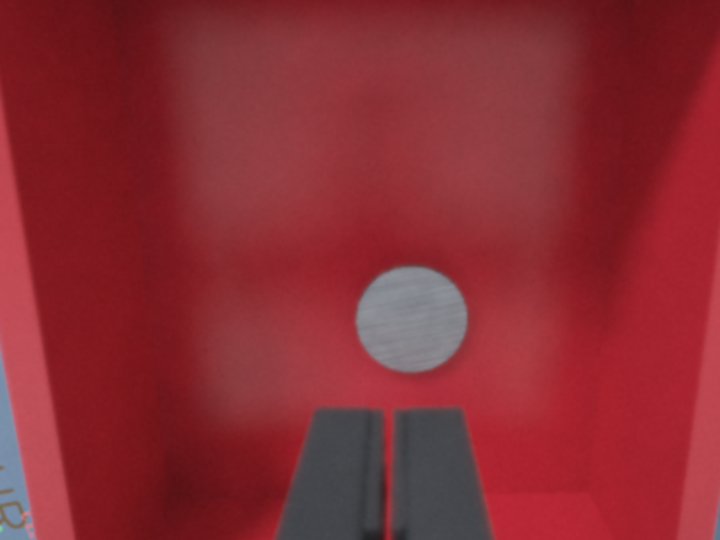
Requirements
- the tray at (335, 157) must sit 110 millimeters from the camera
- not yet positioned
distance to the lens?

122 millimeters

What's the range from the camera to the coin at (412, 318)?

128 millimeters

